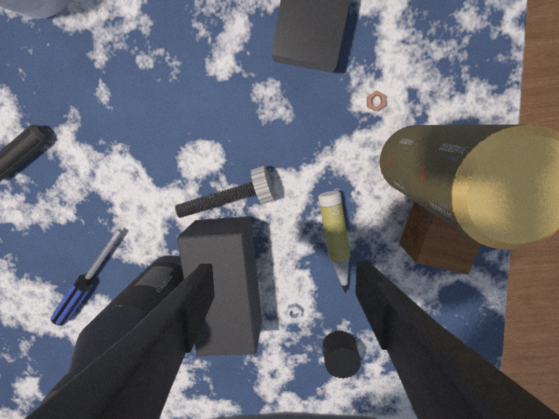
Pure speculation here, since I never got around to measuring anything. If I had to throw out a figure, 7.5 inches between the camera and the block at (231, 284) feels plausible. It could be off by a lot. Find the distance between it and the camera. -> roughly 9.7 inches
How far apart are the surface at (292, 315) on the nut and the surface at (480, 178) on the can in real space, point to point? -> roughly 8.3 inches
